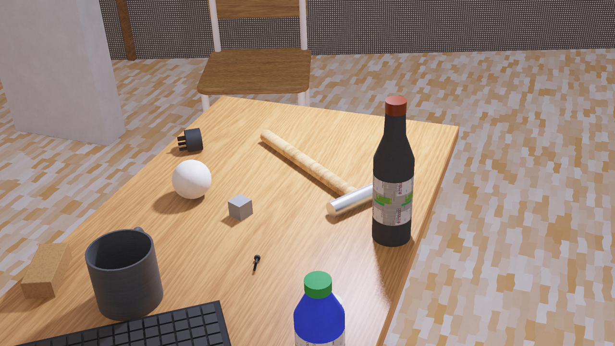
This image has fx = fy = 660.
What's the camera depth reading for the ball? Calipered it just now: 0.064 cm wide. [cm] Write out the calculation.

0.064 cm can't be right, so I'll go by the picture.
Physical size ≈ 6.4 cm
Endpoints: (177, 165), (205, 192)
Size in pixels = √((205 − 177)² + (192 − 165)²) = 39 px
Distance = focal length × physical size / size in pixels = 660 × 6.4 / 39 = 108.3 cm
